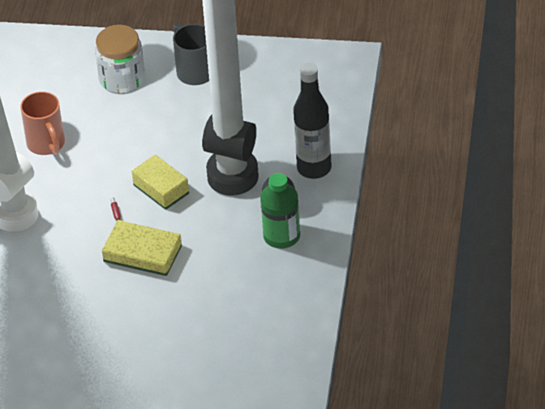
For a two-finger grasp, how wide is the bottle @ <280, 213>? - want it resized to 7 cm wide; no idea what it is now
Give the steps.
Distance from the camera ~ 453.5 cm
Edges: (261, 212), (299, 209)
Size in the image = sqrt((299 - 261)**2 + (212 - 209)**2) = 38 px
Focal length ~ 2750 px
Physical size = distance from the camera * size in the image / focal length = 453.5 * 38 / 2750 = 6.3 cm
